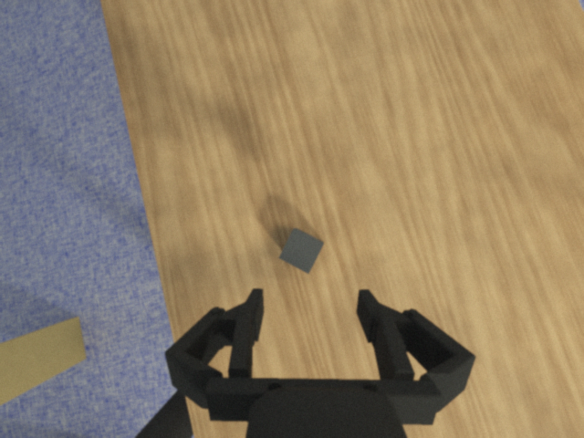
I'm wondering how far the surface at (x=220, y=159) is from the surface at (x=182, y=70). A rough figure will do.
Somewhere around 14 cm.
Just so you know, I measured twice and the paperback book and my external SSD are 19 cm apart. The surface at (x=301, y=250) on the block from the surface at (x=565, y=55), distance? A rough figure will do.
approx 35 cm
